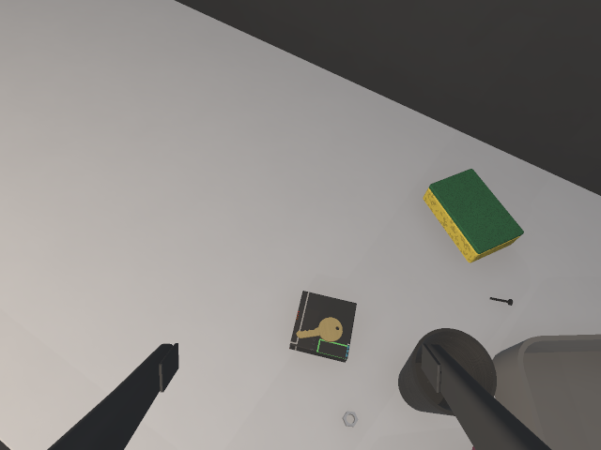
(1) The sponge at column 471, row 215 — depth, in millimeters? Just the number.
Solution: 486
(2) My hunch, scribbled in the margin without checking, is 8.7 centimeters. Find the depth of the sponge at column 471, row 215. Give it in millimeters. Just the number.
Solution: 486
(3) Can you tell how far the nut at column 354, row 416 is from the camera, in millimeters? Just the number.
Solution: 394
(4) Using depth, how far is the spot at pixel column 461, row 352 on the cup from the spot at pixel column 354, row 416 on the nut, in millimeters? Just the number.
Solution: 120
